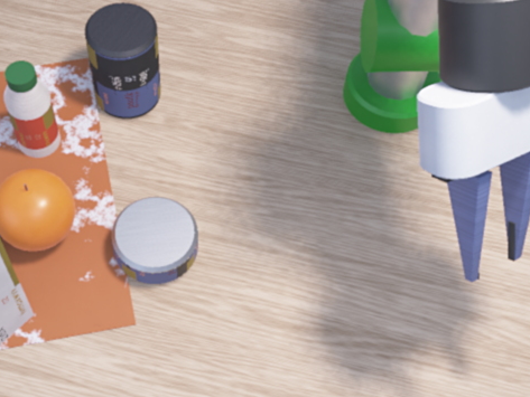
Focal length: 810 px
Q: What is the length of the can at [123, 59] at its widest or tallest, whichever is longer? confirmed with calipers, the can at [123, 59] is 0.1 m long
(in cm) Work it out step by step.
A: Real size: about 10.0 cm, as given
So the length is 10.0 cm.
